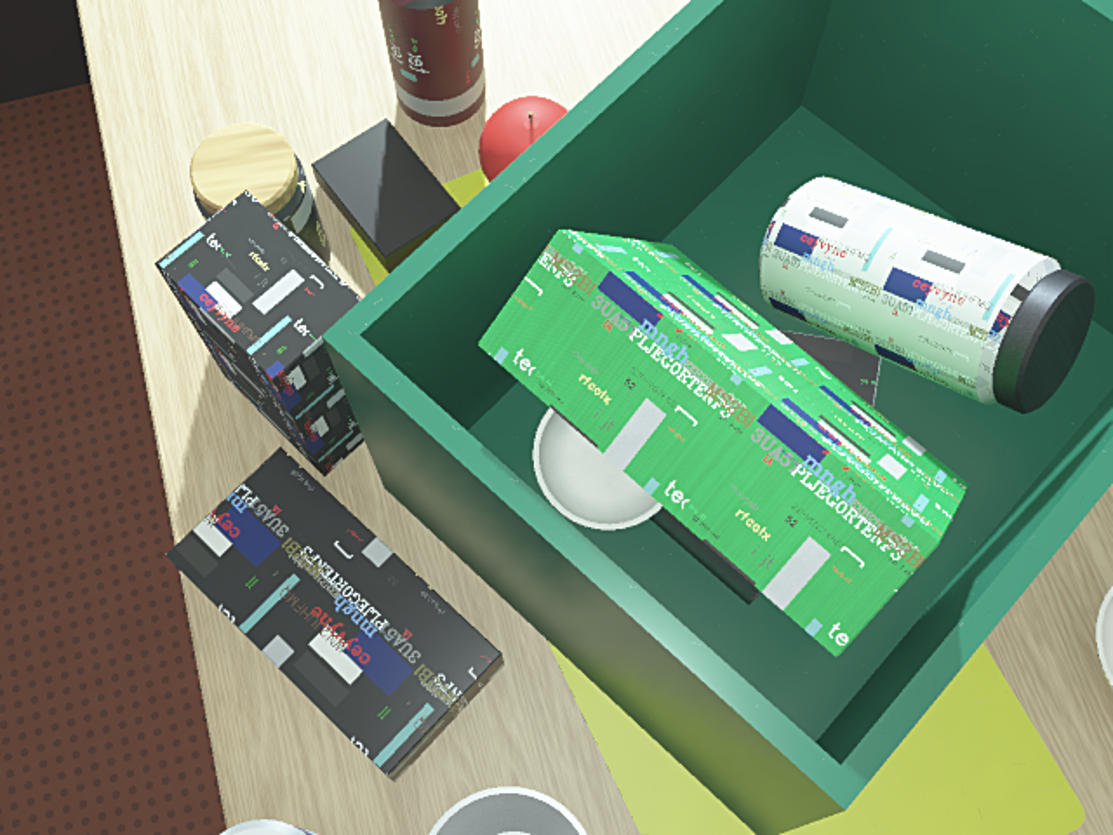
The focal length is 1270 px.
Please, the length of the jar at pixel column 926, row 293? 16.3 cm
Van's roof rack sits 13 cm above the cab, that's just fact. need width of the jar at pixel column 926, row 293 7.3 cm
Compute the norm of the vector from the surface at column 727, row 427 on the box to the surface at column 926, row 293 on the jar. 15.7 cm
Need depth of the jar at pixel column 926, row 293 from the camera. 60.6 cm
